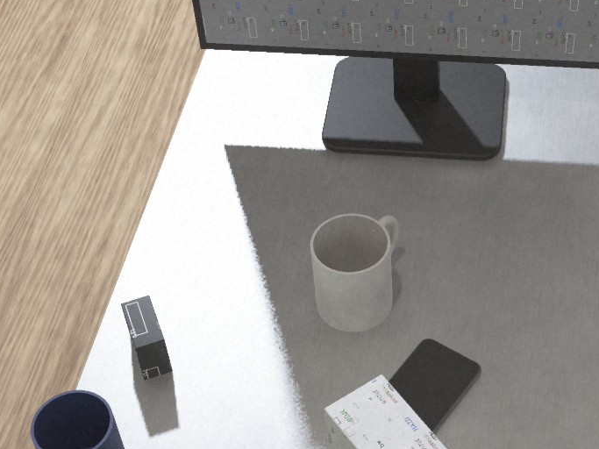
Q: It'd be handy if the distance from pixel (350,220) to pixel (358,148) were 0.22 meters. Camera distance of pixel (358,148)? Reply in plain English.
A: The z-distance from the camera to pixel (358,148) is 1.58 meters.
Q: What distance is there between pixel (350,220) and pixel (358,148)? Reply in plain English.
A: The segment joining pixel (350,220) and pixel (358,148) has a length of 0.21 meters.
